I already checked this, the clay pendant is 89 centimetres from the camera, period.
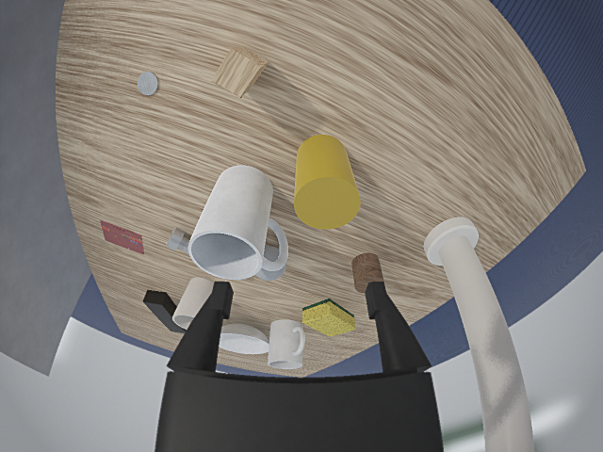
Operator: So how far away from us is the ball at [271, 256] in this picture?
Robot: About 31.9 centimetres
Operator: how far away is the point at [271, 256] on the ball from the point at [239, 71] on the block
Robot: About 22.5 centimetres
